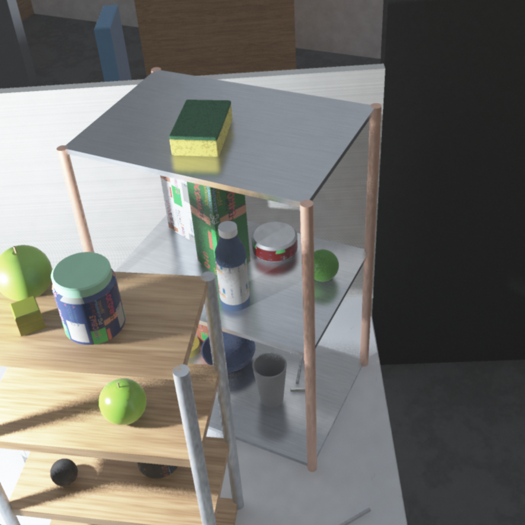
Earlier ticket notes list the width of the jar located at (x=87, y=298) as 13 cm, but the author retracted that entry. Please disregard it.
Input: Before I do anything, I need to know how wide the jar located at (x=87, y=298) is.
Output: I'd put it at 7.4 cm.
